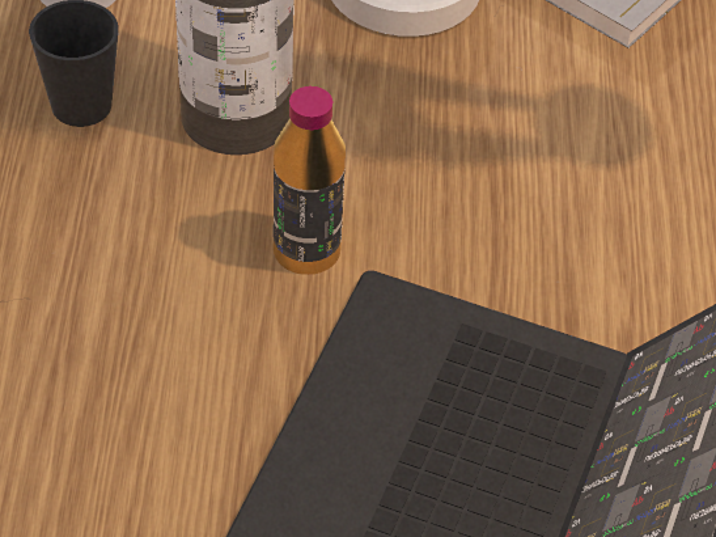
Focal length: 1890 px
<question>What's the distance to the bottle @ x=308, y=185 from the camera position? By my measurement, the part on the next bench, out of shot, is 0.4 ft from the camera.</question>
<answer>4.4 ft</answer>
